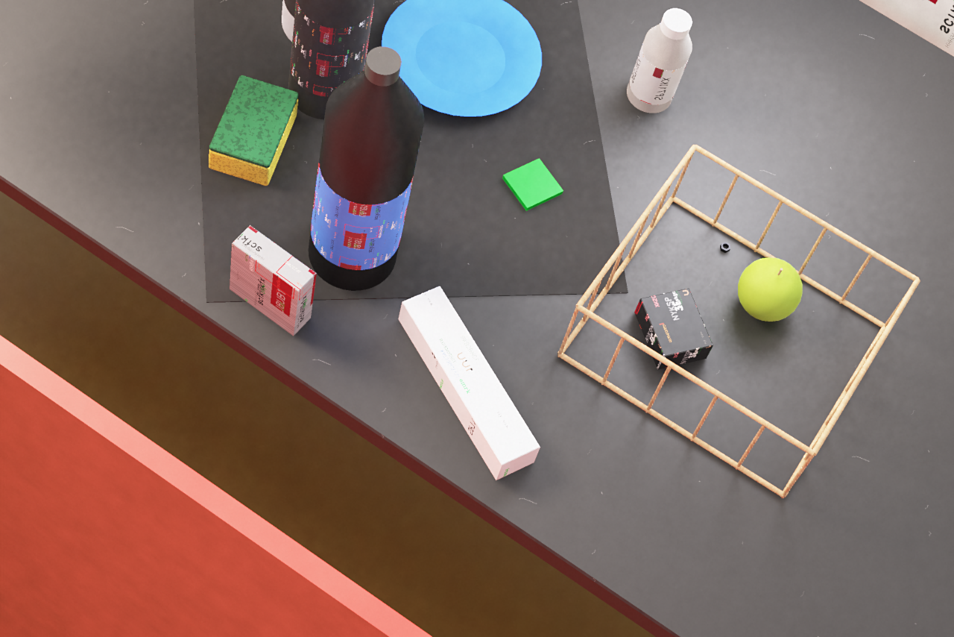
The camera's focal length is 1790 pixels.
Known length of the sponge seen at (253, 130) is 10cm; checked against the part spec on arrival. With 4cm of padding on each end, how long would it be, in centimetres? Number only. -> 18
